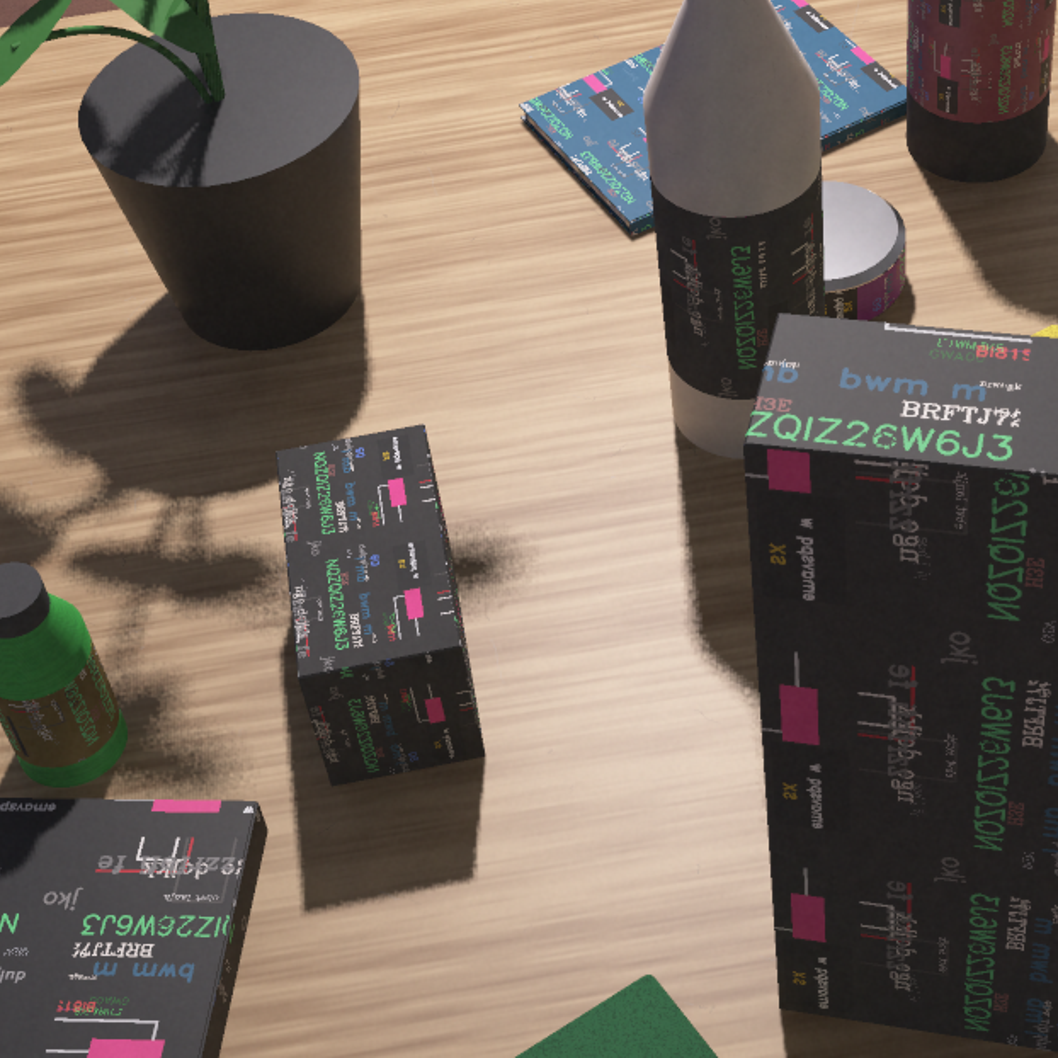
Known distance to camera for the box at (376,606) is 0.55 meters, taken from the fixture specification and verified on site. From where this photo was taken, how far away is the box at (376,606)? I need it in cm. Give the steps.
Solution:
Distance ≈ 55.0 cm (given)
There's nothing to calculate: the depth is 55.0 cm.
